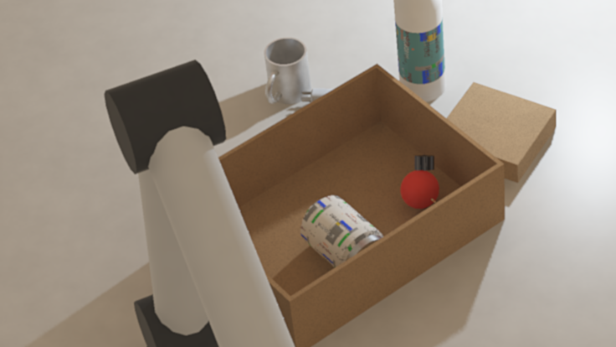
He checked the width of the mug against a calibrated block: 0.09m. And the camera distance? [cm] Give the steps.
Physical size = 9.0 cm (given)
Endpoints: (266, 71), (308, 69)
Apparent size = sqrt((308 - 266)^2 + (71 - 69)^2) = 42 px
Focal length ≈ 1940 px
Distance from the camera = focal length * physical size / apparent size = 1940 * 9.0 / 42 = 415.7 cm
